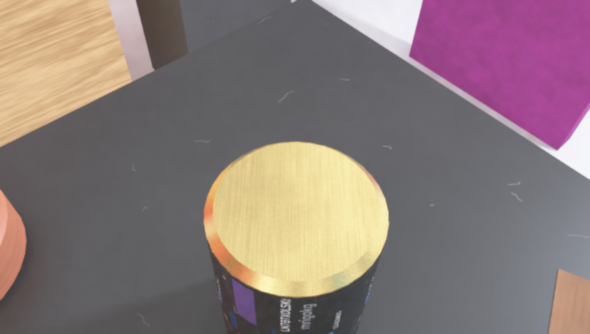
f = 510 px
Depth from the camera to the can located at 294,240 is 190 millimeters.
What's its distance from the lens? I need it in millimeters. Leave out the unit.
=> 190
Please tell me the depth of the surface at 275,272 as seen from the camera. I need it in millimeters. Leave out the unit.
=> 182
